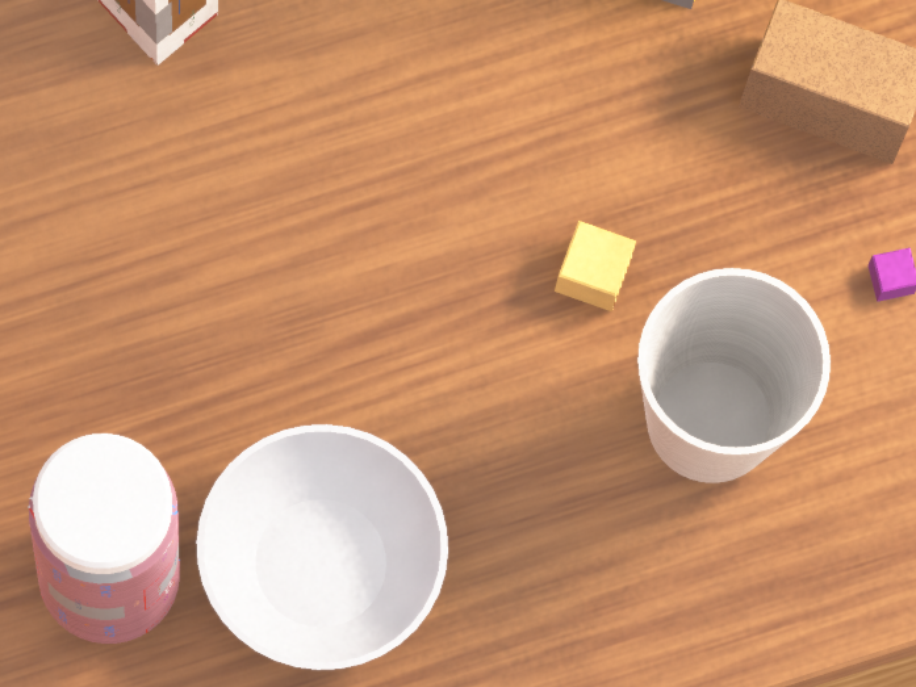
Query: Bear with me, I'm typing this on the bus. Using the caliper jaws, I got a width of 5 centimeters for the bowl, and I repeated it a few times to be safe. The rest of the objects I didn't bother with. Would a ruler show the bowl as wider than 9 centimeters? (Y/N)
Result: N.
